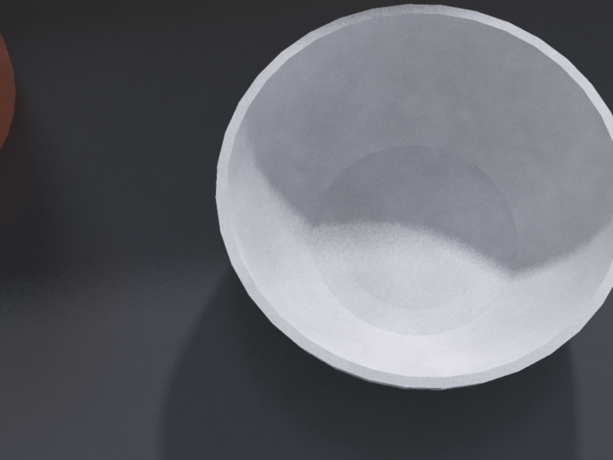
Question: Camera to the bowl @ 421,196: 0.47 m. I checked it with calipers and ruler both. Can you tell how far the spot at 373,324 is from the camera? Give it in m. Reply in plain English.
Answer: 0.45 m from the camera.

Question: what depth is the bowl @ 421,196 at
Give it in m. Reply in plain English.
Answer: It's 0.47 m away.

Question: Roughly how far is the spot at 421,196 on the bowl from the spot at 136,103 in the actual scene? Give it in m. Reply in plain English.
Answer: Straight line: 0.09 m.

